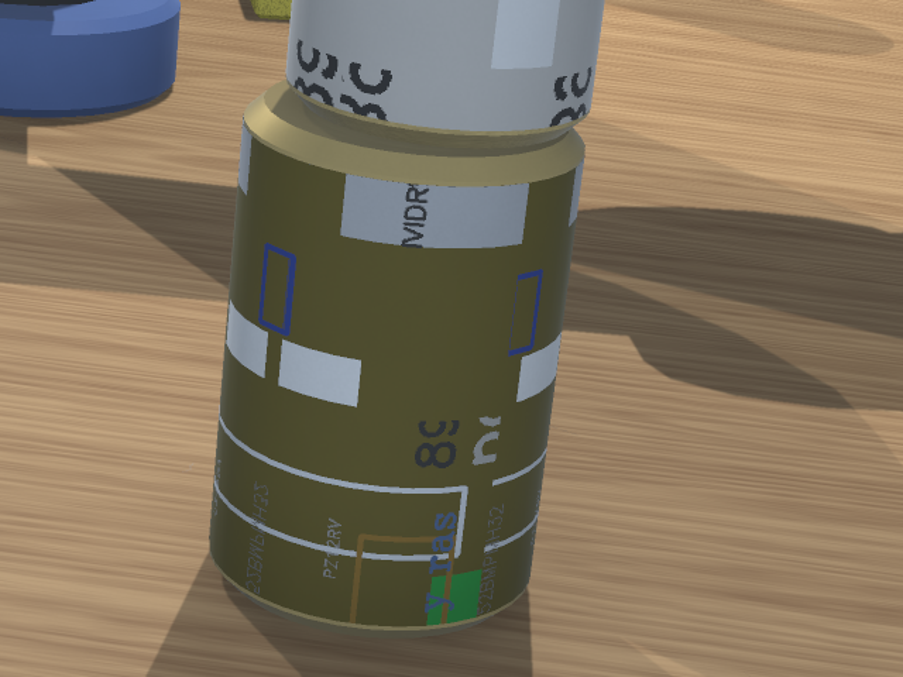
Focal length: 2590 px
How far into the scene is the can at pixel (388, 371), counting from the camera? Approx. 0.539 m.
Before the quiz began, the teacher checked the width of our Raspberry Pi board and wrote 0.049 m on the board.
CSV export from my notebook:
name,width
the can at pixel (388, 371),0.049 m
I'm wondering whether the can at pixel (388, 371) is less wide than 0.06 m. Yep.
